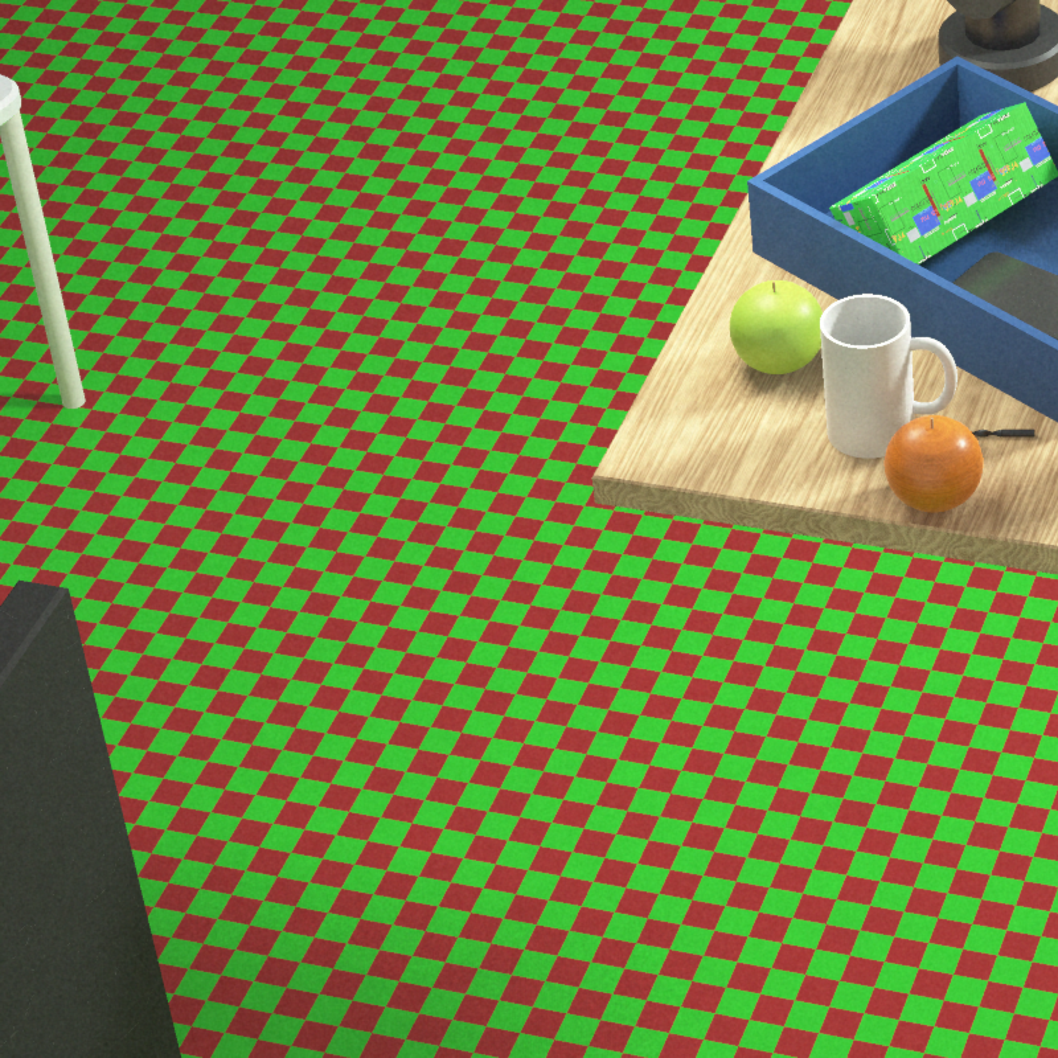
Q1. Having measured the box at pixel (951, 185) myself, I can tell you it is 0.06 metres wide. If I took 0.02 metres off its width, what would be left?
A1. 0.04 metres

